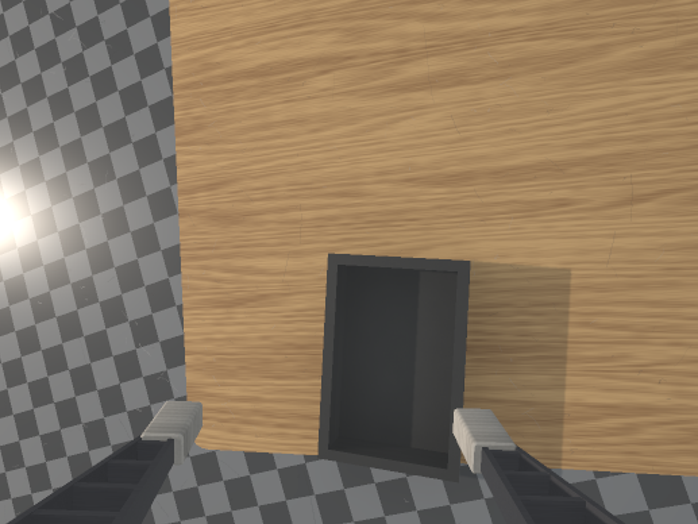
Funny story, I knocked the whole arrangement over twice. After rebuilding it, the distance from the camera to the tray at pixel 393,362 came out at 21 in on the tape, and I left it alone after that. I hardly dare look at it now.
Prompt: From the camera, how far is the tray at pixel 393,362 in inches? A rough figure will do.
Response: 21 in

